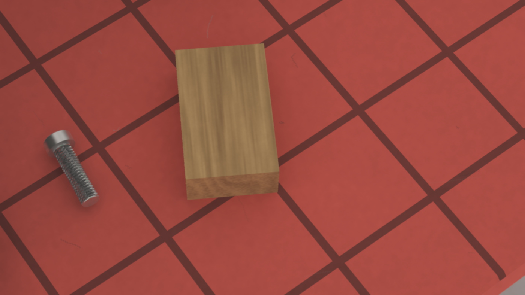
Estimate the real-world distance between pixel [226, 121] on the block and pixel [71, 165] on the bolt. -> ~6.6 centimetres
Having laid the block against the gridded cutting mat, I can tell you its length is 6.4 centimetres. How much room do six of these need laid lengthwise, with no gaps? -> 38.4 centimetres
